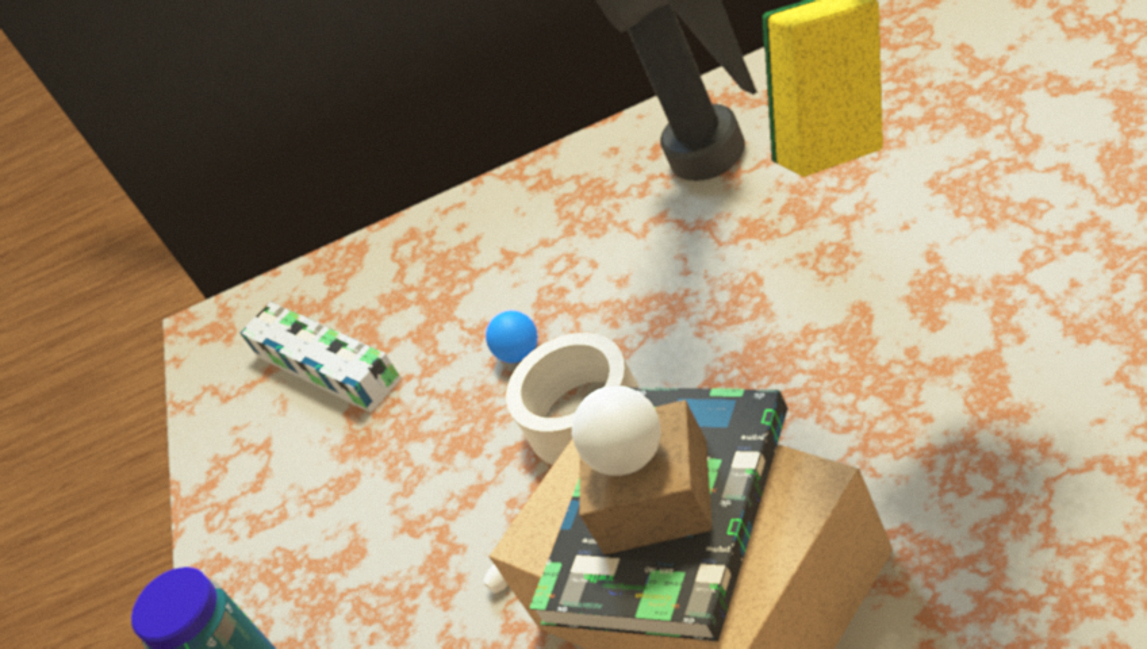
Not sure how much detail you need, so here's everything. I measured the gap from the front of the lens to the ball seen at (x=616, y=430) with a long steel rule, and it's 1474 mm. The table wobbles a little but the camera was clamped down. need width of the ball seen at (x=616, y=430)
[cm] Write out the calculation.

Depth ≈ 147.4 cm (your figure)
Endpoints: (572, 431), (660, 431)
Apparent size = 660 - 572 = 88 px
Focal length ≈ 1720 px
True size = depth · apparent size / focal length = 147.4 · 88 / 1720 = 7.5 cm
